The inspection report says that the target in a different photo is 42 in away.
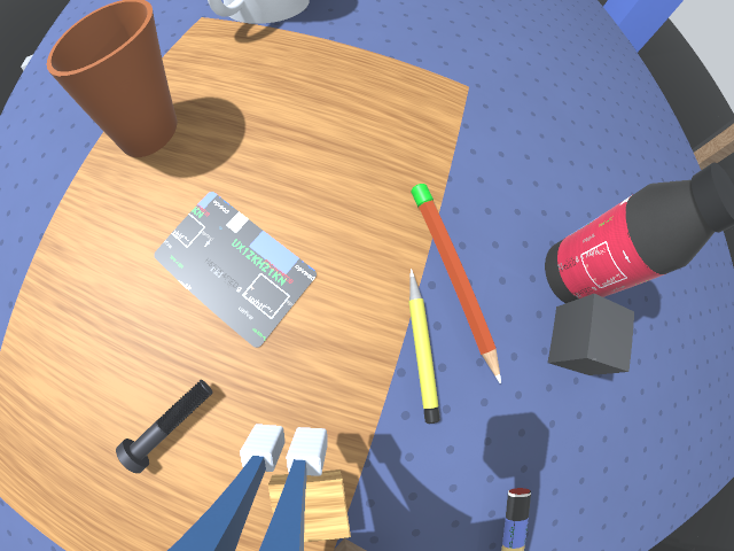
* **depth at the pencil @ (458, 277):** 7.9 in
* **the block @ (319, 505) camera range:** 5.8 in
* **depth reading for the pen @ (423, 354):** 7.4 in
